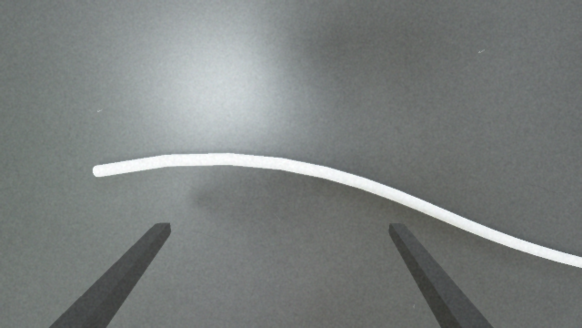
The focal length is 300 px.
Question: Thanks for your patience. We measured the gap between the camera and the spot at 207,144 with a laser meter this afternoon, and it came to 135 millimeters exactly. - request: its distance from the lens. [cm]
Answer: 13.5

